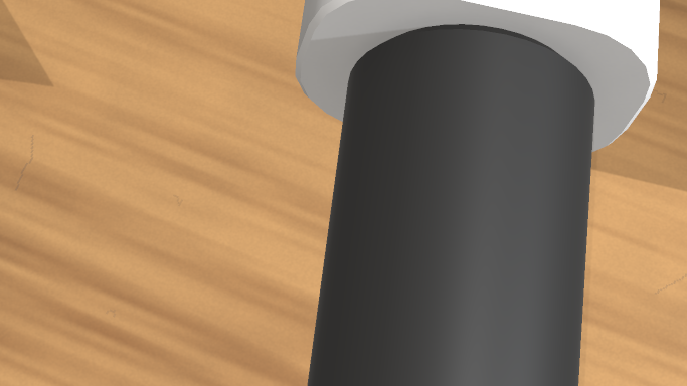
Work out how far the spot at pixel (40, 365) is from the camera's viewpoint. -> around 18 inches
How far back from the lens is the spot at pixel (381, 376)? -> around 11.6 inches
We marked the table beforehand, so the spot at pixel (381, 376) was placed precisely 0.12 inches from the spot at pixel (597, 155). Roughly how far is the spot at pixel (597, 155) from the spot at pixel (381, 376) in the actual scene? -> It looks closer to 7.9 inches, so I'd double-check that 0.12 inches.
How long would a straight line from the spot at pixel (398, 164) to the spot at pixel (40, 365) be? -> around 6.8 inches
